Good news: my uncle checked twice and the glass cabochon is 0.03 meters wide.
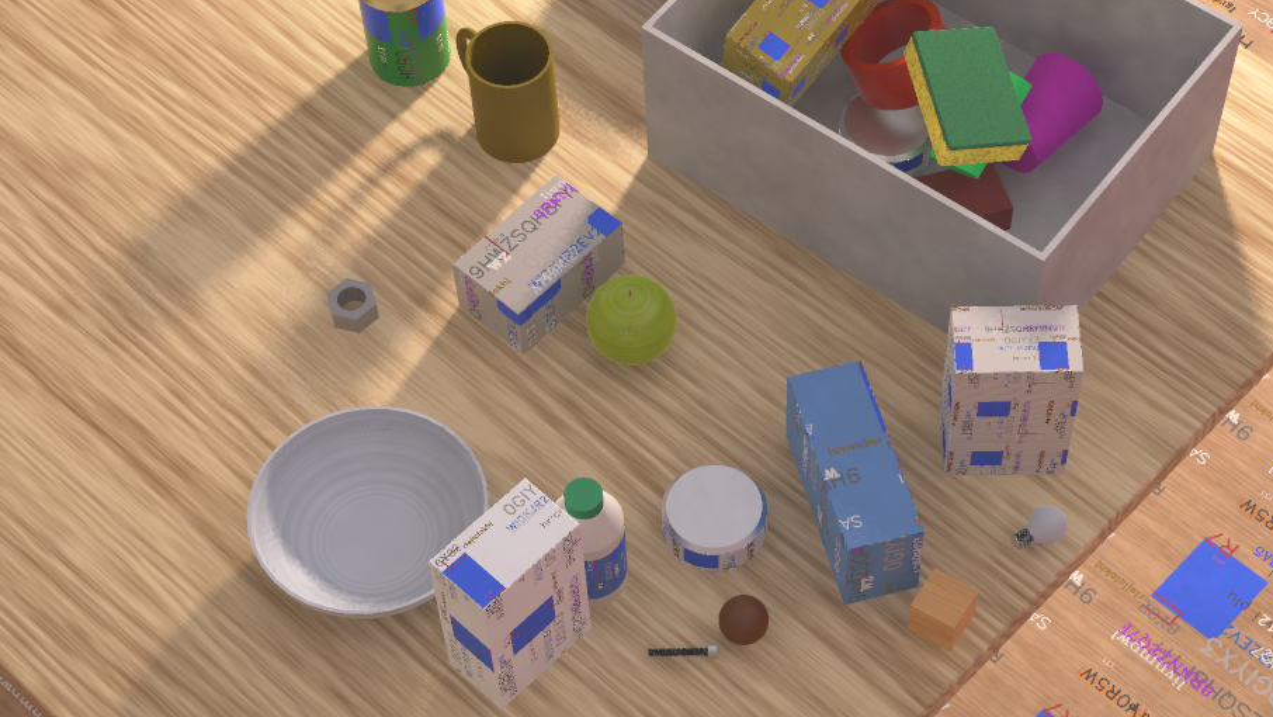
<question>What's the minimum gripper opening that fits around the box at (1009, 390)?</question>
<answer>0.11 meters</answer>
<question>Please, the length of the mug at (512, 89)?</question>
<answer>0.12 meters</answer>
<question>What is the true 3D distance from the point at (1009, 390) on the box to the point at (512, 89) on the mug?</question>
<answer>0.52 meters</answer>
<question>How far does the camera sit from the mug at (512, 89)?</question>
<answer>2.25 meters</answer>
